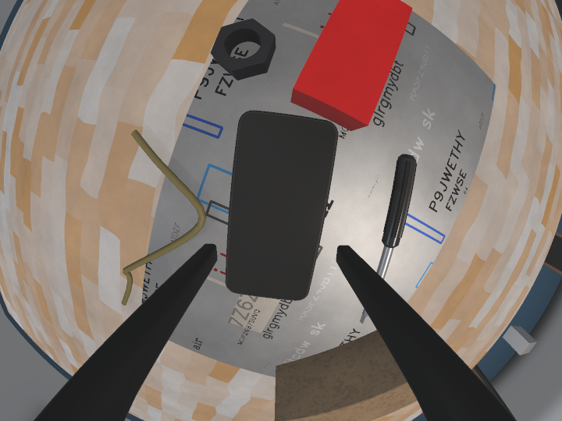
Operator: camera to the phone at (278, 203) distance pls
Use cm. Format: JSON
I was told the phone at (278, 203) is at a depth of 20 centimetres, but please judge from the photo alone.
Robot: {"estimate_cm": 15.4}
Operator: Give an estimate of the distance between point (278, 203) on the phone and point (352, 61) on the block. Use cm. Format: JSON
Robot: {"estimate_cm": 10.6}
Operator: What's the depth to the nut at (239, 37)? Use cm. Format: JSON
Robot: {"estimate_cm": 12.2}
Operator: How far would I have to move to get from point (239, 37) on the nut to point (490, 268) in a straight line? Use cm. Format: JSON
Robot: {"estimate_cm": 35.7}
